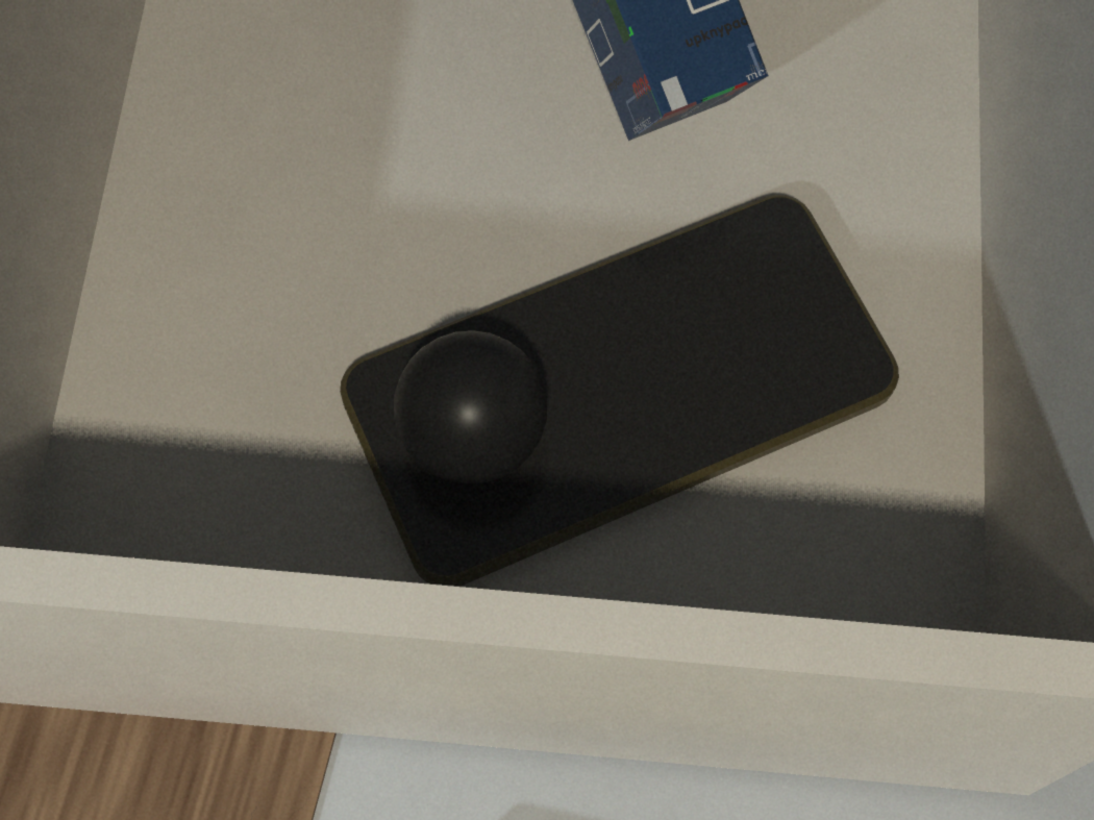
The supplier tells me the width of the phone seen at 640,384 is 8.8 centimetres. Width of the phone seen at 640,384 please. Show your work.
Physical span = 8.8 cm (as stated)
There's nothing to calculate: the width is 8.8 cm.
